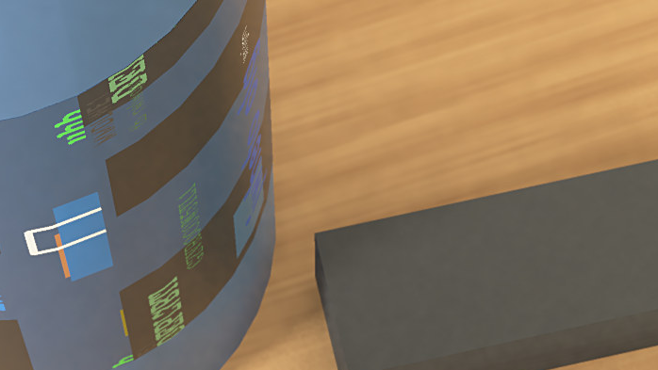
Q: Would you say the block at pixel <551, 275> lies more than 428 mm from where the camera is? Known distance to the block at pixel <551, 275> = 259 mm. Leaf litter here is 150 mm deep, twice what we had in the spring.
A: no
